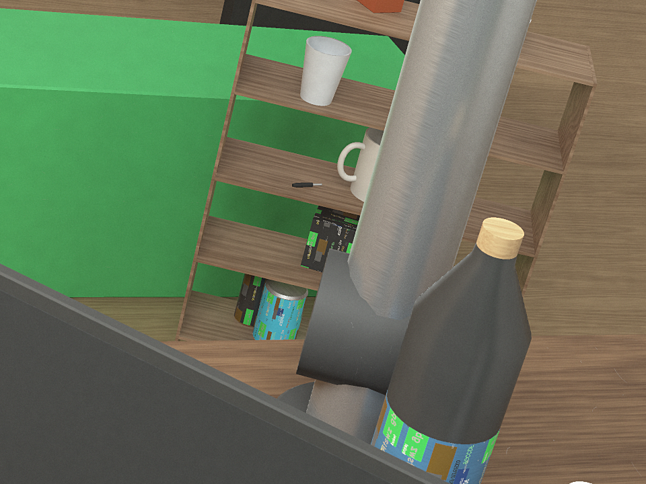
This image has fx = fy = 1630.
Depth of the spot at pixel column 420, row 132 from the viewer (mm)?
1208
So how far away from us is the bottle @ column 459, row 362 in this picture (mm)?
1142
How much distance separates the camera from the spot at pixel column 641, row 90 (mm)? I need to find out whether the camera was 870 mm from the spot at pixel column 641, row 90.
4678
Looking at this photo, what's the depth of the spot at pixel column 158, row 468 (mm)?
791
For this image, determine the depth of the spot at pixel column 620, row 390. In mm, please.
1595
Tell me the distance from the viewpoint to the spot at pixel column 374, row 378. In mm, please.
1290
